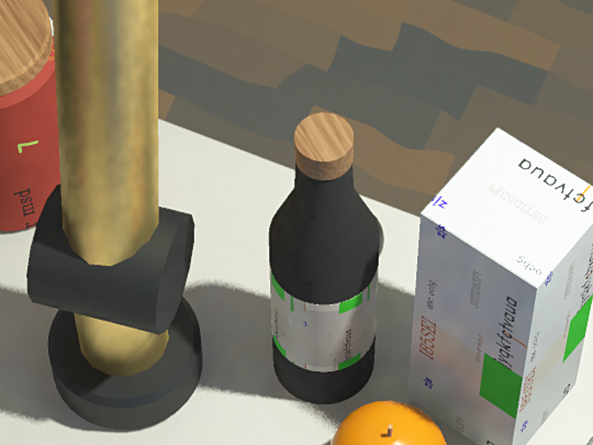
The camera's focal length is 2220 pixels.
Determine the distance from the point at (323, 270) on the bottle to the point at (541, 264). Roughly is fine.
Around 5 in.
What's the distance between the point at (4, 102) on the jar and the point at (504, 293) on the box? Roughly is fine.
Around 12 in.
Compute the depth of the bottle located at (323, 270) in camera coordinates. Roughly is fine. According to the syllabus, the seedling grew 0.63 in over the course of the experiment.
Around 46 in.
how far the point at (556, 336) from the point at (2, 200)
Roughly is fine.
Around 14 in.
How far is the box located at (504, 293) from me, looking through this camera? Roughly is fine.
Around 45 in.
